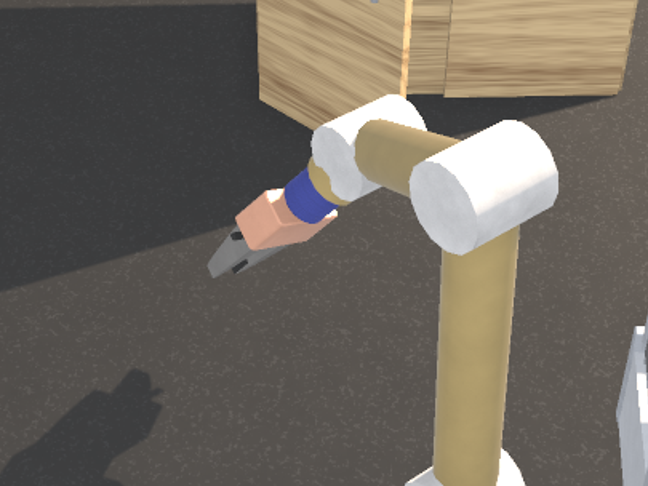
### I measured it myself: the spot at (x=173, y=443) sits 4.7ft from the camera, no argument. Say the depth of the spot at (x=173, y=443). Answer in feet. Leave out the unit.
4.7

